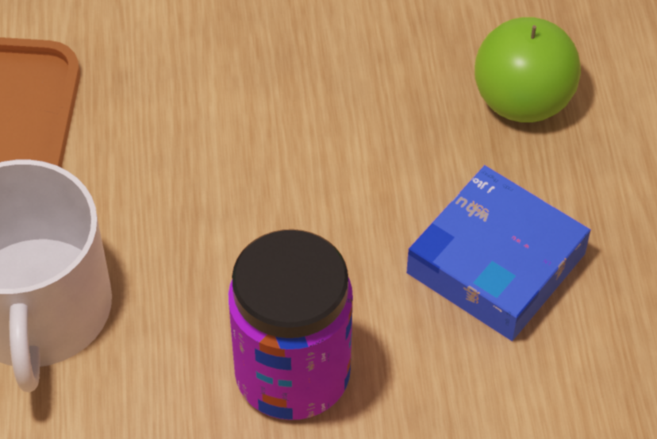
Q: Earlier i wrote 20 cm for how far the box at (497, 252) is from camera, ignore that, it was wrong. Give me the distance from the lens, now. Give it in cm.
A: That's 97.4 cm.
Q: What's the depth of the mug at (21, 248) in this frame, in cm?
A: Maybe 100.2 cm.
